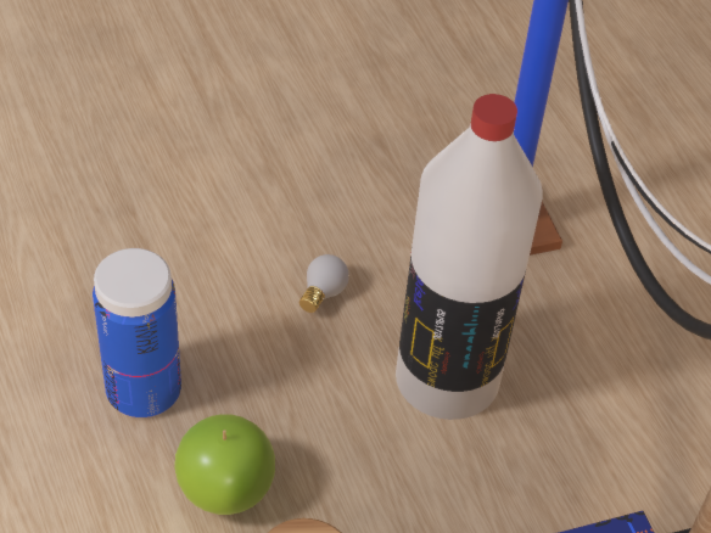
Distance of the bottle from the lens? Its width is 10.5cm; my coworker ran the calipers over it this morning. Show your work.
True size ~ 10.5 cm (given)
Edge pixels: (412, 248), (526, 264)
Size in the image = sqrt((526 - 412)**2 + (264 - 248)**2) = 115 px
Focal length ~ 1480 px
Distance from the camera = focal length * true size / size in the image = 1480 * 10.5 / 115 = 135.1 cm
